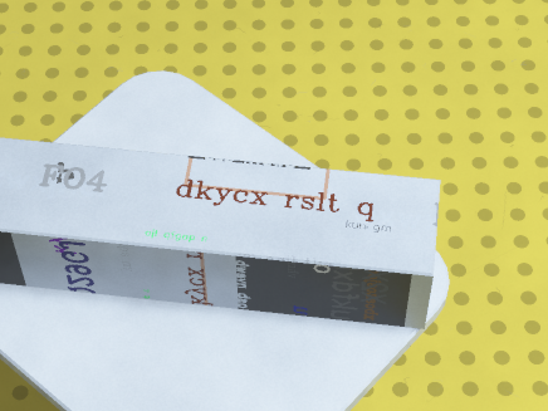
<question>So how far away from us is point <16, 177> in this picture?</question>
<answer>20 in.</answer>
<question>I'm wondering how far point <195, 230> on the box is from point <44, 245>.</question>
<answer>2.2 in.</answer>
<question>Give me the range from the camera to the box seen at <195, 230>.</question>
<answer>19.5 in.</answer>
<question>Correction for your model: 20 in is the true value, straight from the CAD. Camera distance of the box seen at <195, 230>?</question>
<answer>20 in.</answer>
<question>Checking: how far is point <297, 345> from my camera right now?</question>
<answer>20.7 in.</answer>
